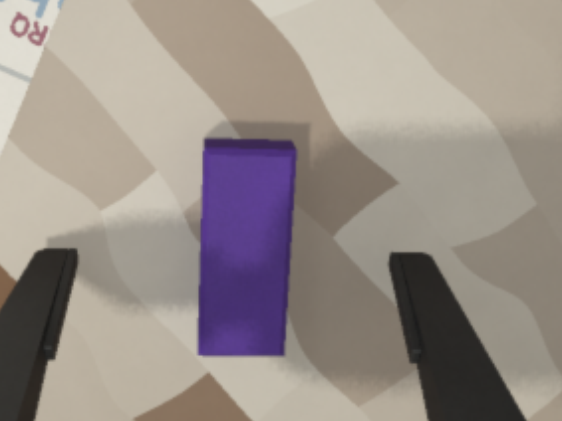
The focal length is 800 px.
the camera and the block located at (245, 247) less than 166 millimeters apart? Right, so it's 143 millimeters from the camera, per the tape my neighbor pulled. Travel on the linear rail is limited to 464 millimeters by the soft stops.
Yes.
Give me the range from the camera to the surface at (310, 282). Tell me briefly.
The depth is 157 millimeters.
